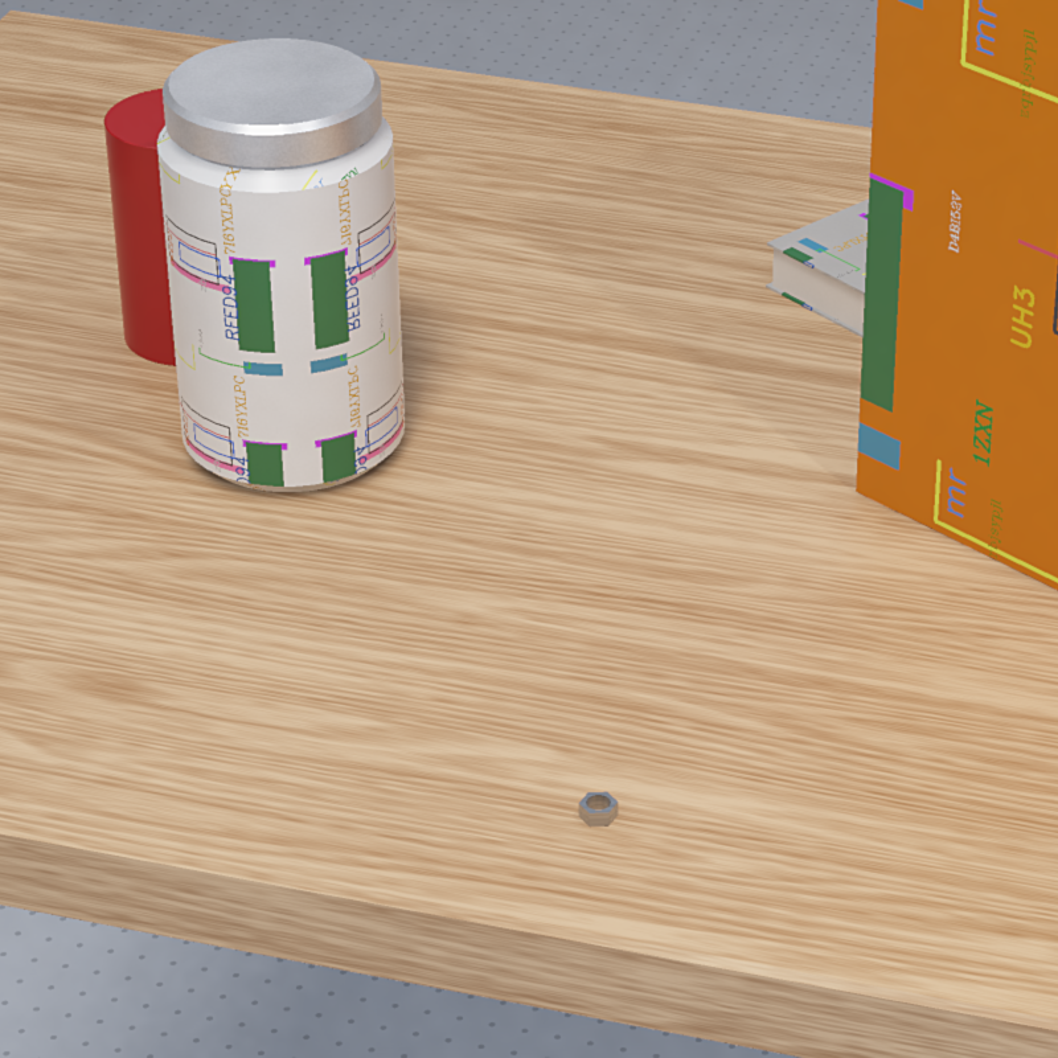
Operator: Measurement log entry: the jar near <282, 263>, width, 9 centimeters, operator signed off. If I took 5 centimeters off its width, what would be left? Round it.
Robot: 4 centimeters.
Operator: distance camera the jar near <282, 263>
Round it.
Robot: 129 centimeters.
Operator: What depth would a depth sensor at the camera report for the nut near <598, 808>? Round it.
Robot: 118 centimeters.
